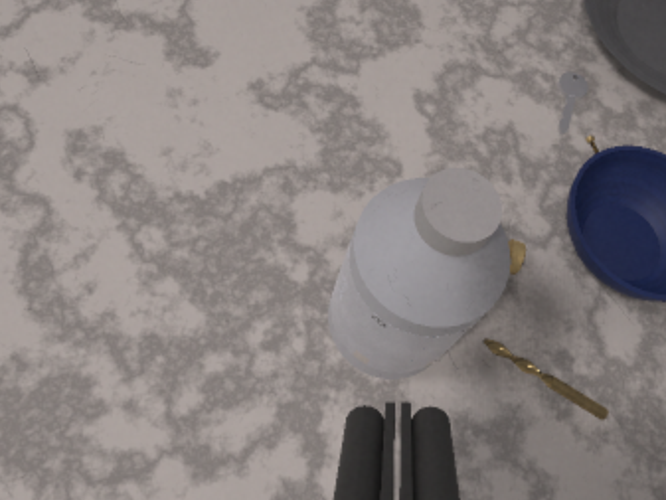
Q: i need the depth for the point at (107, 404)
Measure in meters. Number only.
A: 0.332
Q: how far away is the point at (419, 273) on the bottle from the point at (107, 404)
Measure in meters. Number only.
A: 0.17
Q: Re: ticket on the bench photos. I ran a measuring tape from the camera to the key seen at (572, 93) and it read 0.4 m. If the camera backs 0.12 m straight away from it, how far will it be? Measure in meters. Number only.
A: 0.52
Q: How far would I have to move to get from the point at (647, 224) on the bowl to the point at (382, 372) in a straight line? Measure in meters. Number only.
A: 0.18
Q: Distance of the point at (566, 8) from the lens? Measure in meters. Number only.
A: 0.432
